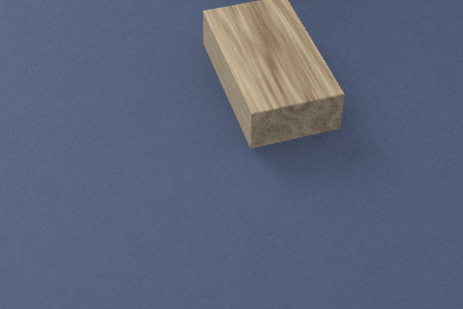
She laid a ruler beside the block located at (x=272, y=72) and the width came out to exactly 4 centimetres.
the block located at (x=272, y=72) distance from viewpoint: 32 centimetres
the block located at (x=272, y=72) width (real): 4 centimetres
